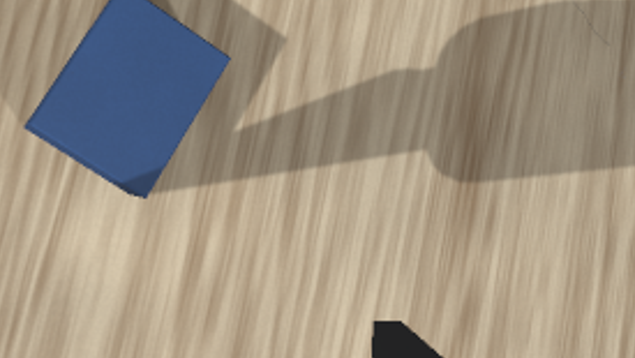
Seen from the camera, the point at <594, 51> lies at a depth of 22 centimeters.
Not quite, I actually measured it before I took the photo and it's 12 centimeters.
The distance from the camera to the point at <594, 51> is 12 centimeters.
